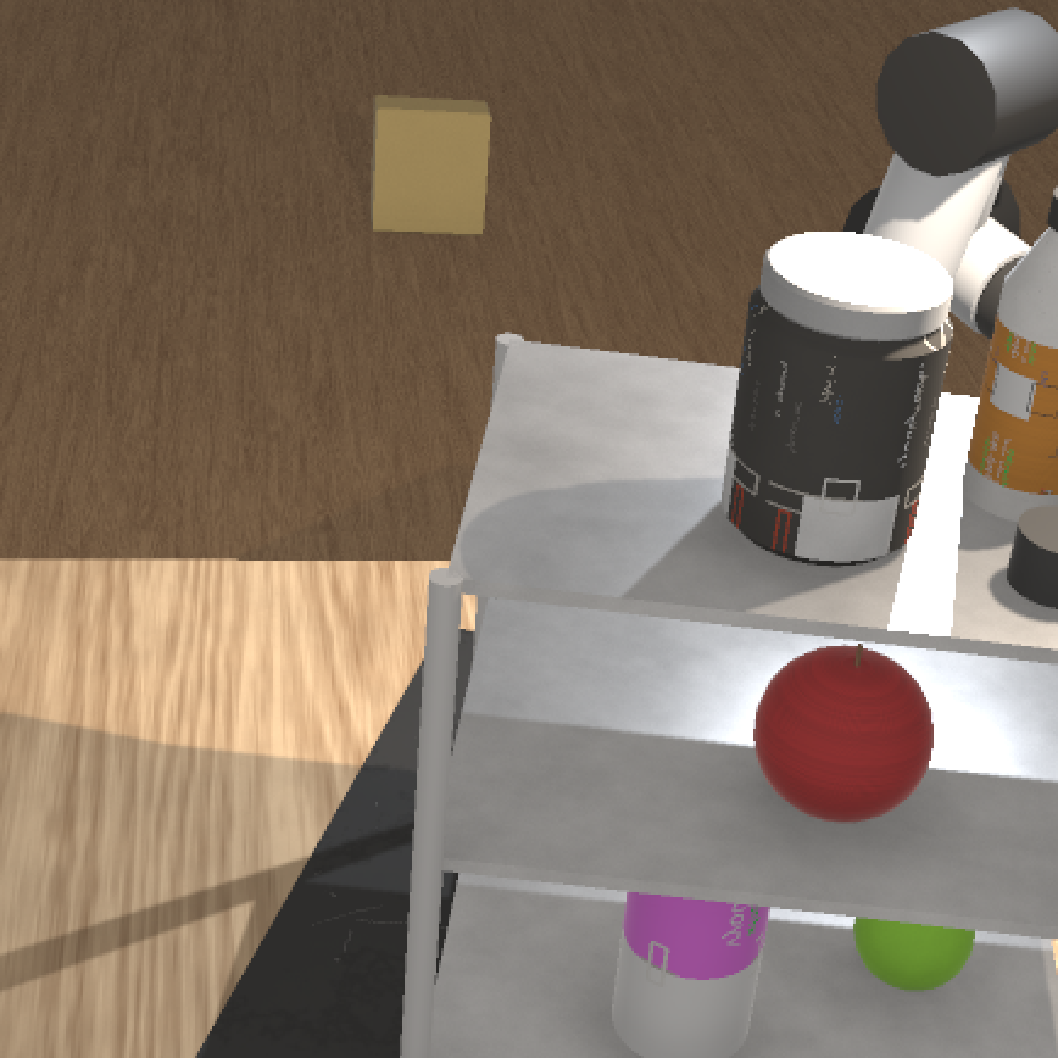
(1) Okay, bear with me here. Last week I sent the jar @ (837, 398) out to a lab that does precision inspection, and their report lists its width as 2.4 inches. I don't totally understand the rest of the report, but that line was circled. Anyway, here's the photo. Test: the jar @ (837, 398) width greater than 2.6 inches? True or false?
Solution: False
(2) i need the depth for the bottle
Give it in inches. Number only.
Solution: 26.5
